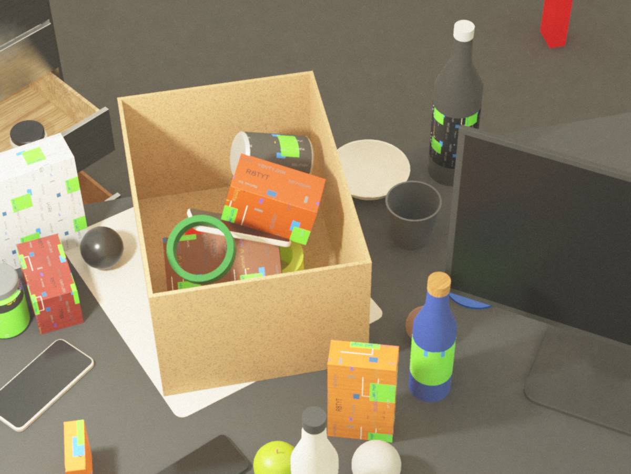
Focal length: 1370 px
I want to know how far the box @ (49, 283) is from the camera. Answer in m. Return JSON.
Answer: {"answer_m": 2.01}
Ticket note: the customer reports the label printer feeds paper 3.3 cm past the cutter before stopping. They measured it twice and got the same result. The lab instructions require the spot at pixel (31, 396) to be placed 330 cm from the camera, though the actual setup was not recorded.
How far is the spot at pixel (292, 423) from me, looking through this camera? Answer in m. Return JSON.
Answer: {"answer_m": 1.93}
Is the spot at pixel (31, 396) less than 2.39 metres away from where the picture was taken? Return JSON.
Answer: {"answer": true}
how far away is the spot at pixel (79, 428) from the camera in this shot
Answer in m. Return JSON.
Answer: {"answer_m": 1.82}
